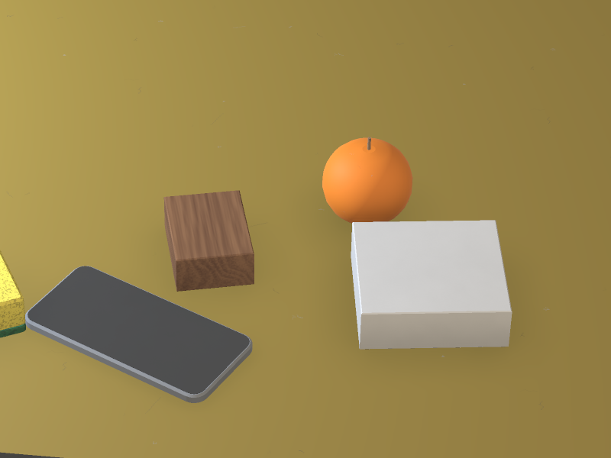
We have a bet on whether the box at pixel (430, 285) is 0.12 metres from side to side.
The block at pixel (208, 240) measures 0.06 metres across.
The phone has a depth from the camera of 1.55 metres.
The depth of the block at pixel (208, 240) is 1.6 metres.
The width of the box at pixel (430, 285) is 0.11 metres.
